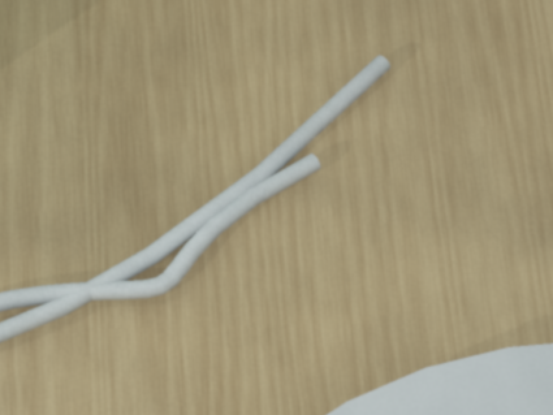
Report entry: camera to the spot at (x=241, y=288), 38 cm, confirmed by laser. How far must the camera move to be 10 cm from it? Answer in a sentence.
Going by the figure you gave, it's 28 cm.
